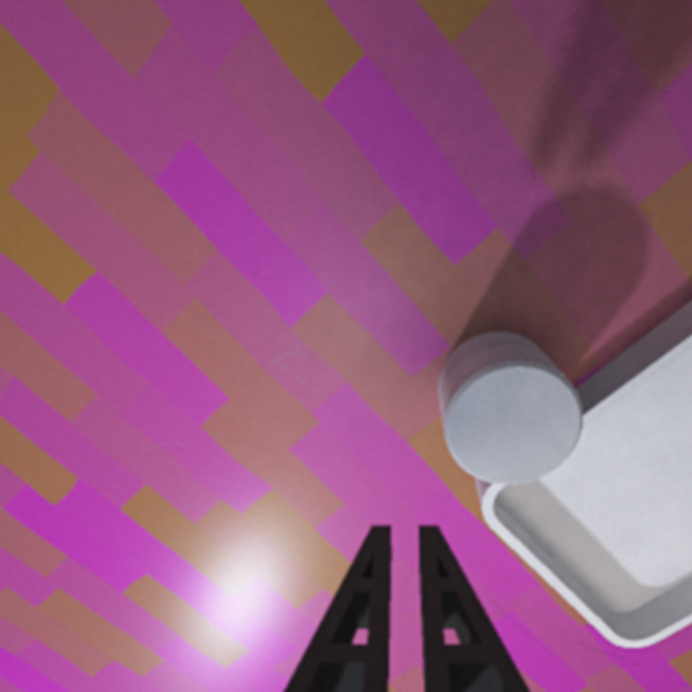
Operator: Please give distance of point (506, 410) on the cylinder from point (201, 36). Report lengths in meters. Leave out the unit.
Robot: 0.13
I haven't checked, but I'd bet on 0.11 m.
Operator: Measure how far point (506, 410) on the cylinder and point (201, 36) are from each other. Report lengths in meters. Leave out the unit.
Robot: 0.13
